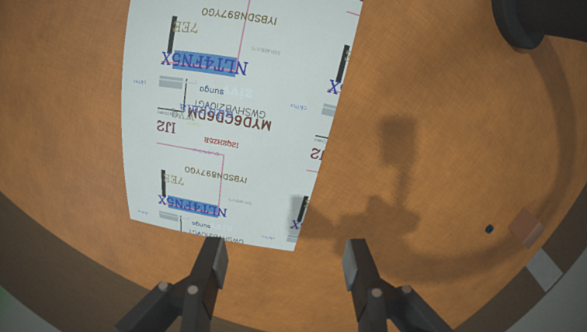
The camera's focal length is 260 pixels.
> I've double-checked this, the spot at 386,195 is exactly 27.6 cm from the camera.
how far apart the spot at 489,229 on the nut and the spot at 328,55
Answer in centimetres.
Approx. 34.3 cm
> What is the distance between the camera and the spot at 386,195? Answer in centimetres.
27.6 cm
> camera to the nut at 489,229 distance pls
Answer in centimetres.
Approx. 30.8 cm
